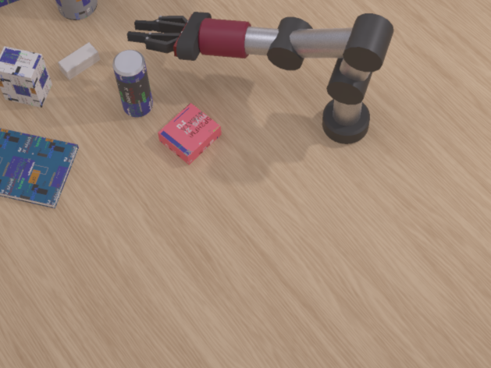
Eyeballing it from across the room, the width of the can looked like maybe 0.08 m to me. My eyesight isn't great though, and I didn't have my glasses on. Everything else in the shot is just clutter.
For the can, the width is 0.05 m.
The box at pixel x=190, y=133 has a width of 0.09 m.
